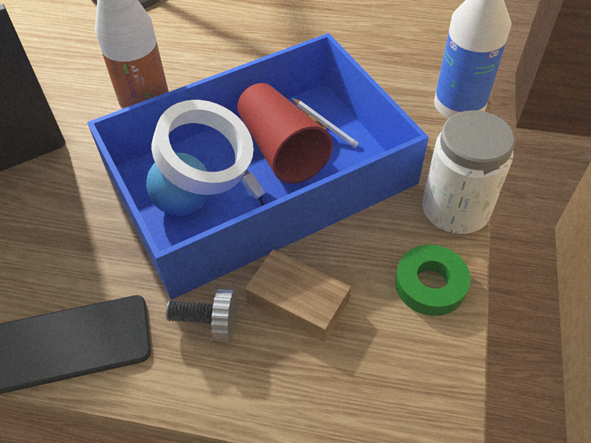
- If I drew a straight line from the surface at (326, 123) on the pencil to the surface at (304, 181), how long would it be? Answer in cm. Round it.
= 8
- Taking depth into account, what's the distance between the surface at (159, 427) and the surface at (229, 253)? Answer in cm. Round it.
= 17
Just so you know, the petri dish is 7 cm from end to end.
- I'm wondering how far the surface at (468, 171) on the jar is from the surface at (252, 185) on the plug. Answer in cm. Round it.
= 23
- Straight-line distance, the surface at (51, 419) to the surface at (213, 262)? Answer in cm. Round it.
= 91
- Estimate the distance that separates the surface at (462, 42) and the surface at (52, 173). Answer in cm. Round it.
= 49
